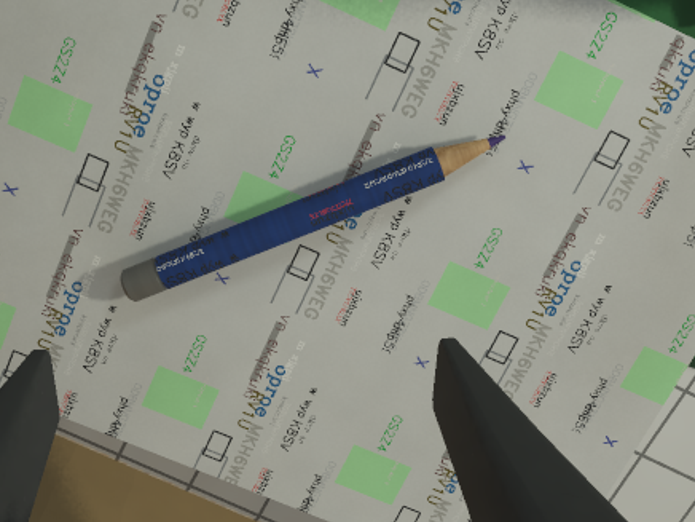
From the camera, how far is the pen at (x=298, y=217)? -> around 0.214m
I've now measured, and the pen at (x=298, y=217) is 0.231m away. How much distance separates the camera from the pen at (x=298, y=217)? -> 0.231m
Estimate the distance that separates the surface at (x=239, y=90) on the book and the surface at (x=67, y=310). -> around 0.087m
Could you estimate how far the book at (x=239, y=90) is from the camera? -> around 0.229m
